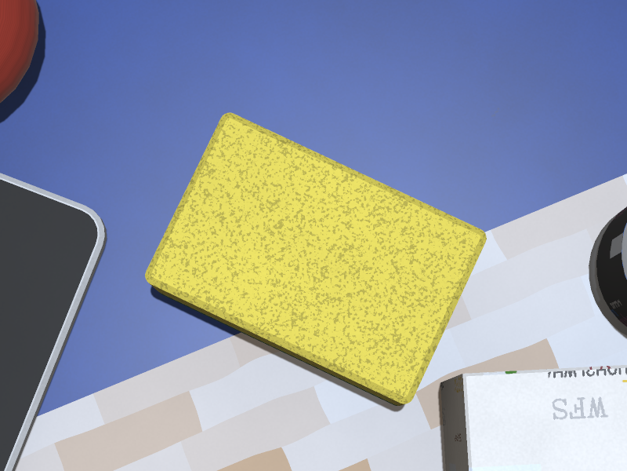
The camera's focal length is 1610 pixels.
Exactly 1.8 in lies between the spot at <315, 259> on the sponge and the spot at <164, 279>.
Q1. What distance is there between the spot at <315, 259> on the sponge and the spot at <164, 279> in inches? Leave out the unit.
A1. 1.8

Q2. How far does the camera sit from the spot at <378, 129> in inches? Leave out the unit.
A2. 21

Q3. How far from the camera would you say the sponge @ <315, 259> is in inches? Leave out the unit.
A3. 19.1

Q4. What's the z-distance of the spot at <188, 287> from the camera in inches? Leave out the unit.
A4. 19

